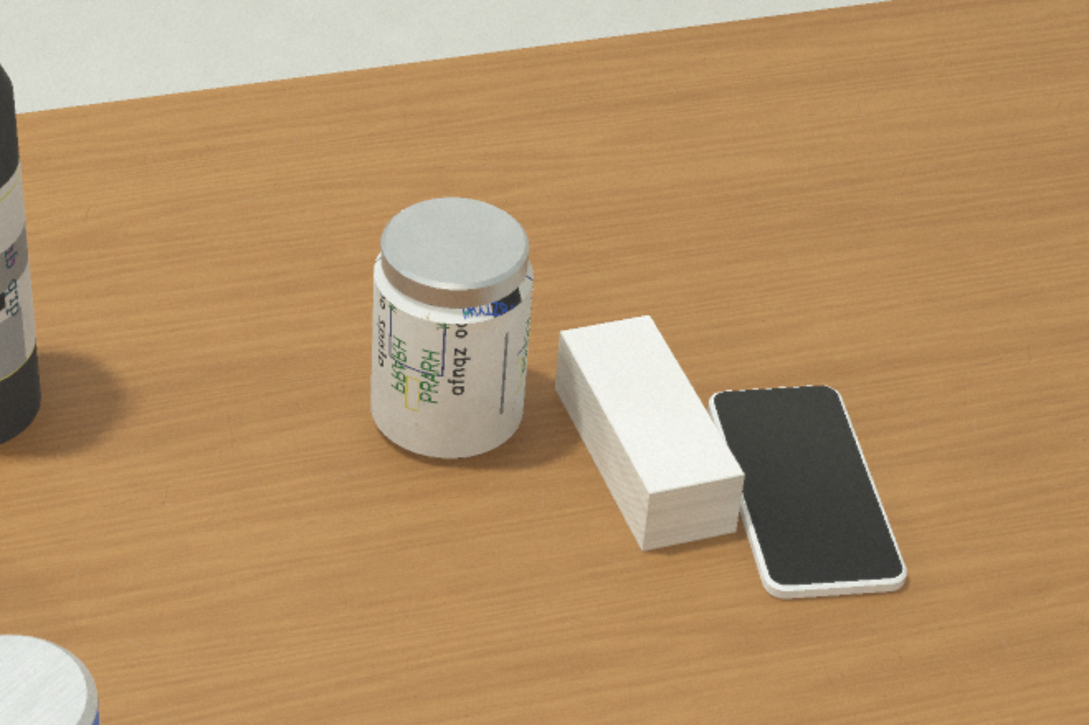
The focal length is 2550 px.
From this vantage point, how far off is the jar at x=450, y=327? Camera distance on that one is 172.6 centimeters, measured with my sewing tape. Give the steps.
Depth ≈ 172.6 cm (from the question)
So the depth is 172.6 cm.
